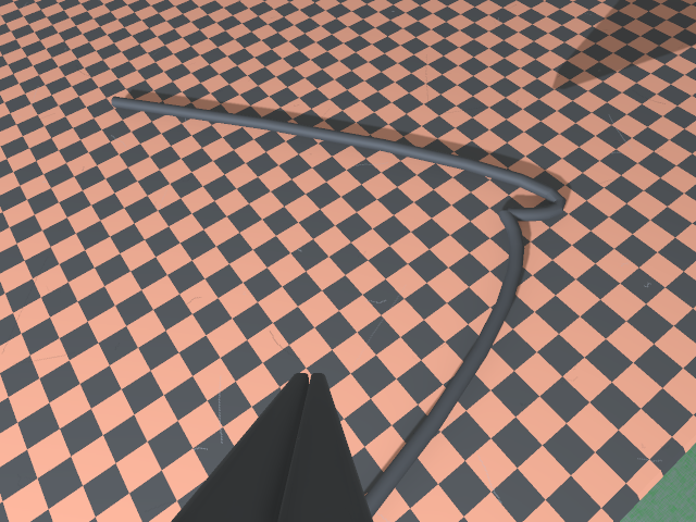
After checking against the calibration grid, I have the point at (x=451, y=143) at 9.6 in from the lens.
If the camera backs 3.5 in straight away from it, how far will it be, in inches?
That comes to 13.1 in.
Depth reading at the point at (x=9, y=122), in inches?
The camera is 10.7 in from the point at (x=9, y=122).
